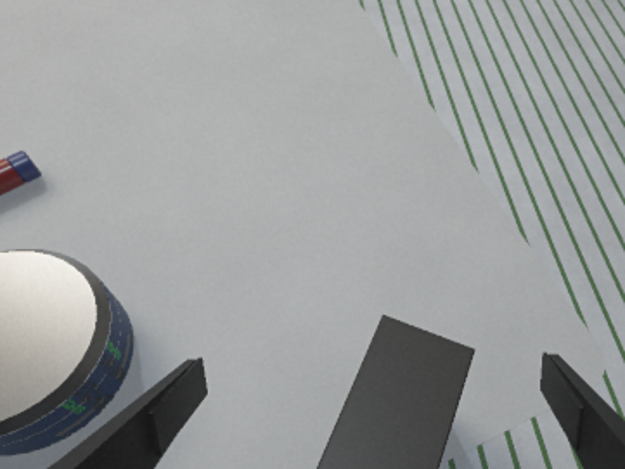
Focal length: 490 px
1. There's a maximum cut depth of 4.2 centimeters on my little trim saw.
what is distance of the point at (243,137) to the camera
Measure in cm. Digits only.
32.5
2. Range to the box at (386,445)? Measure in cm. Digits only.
14.5
